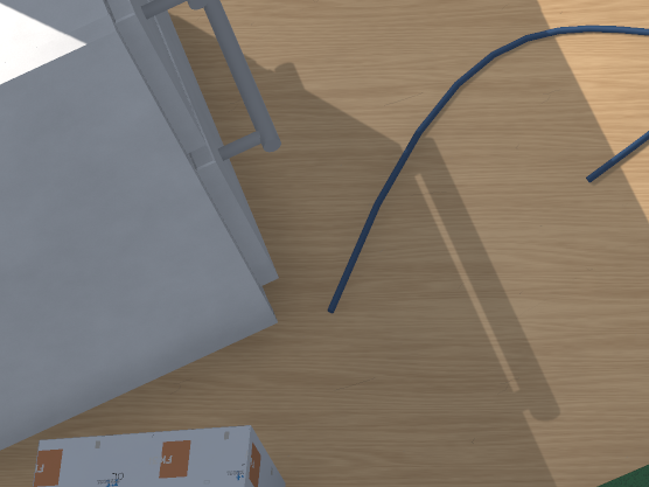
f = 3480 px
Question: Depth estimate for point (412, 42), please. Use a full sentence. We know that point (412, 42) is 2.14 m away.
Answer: Point (412, 42) sits 2.14 m from the camera.

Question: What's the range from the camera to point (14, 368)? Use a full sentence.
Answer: The scene depth at point (14, 368) is 2.01 m.

